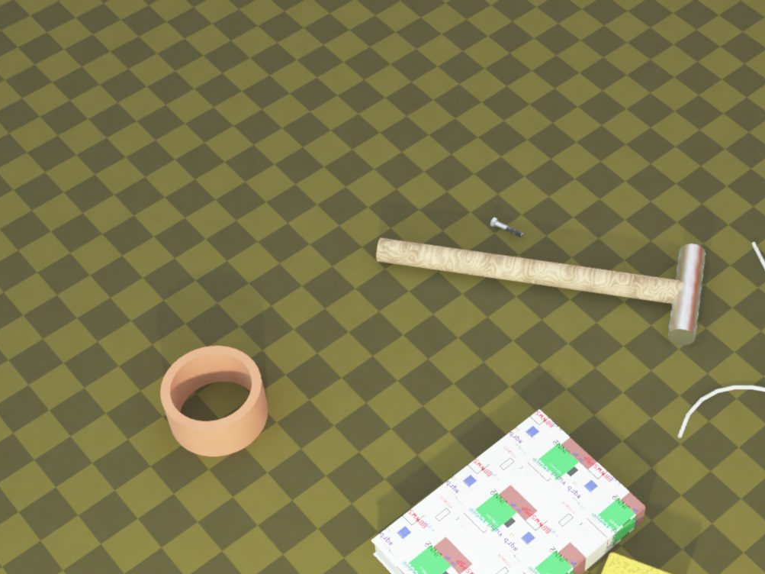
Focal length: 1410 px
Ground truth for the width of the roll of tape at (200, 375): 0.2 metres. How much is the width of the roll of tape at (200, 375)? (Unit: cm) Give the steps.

Actual size ≈ 20.0 cm (given)
There's nothing to calculate: the width is 20.0 cm.
